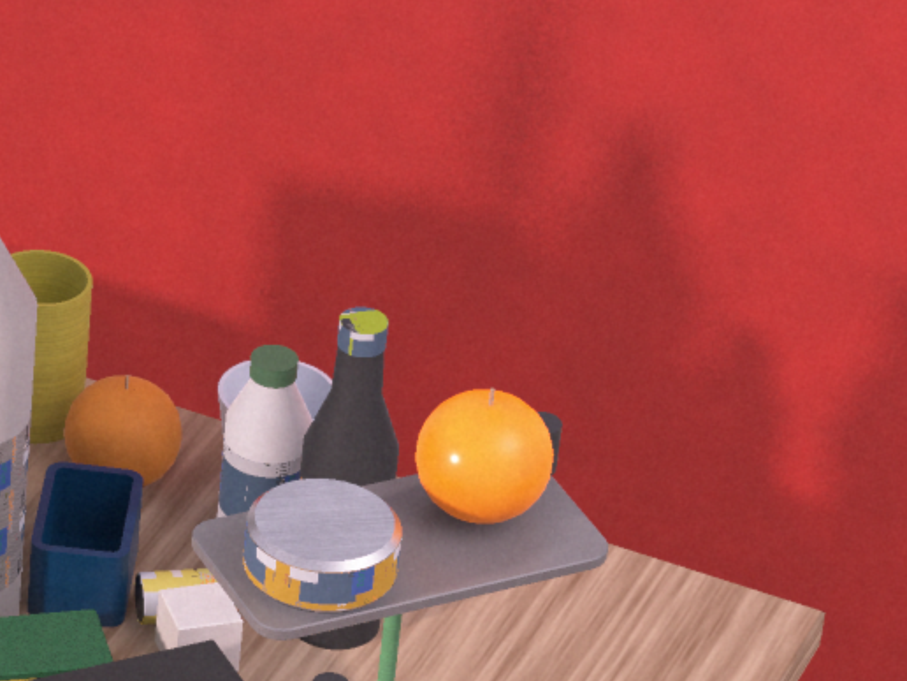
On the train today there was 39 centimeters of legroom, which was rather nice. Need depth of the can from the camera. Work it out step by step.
Physical size ≈ 8.4 cm
Edges: (244, 538), (398, 552)
Apparent size = √((398 - 244)² + (552 - 538)²) = 155 px
Focal length ≈ 5340 px
Depth = focal length · physical size / apparent size = 5340 · 8.4 / 155 = 289.4 cm
